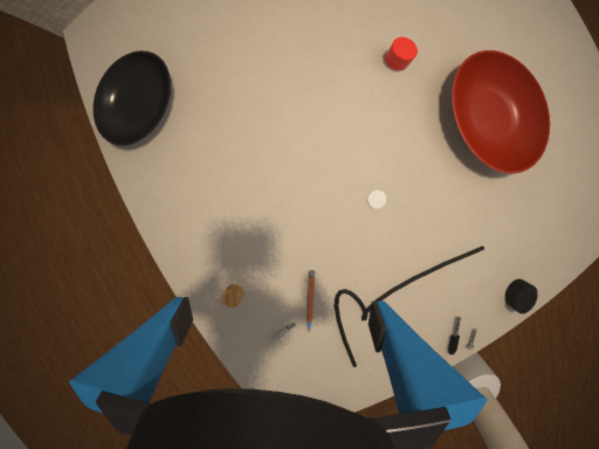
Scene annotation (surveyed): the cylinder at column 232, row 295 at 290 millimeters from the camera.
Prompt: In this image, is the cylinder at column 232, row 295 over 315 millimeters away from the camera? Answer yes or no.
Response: No

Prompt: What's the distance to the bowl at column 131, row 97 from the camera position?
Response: 278 millimeters

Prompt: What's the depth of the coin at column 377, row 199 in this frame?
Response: 282 millimeters

